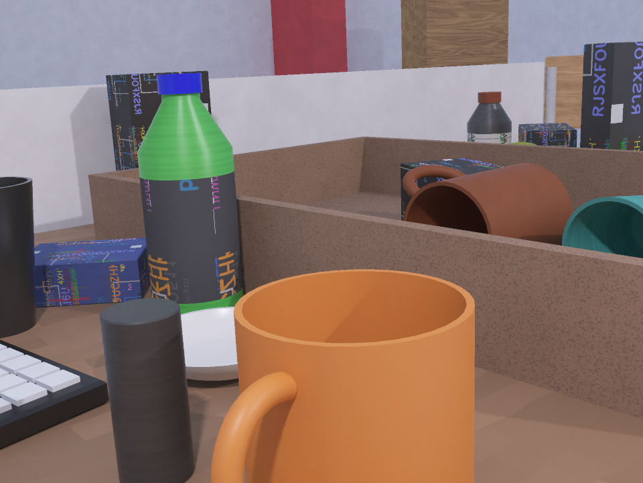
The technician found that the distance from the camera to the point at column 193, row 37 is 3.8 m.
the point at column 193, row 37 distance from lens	3.8 m.
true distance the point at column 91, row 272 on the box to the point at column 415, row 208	0.25 m.
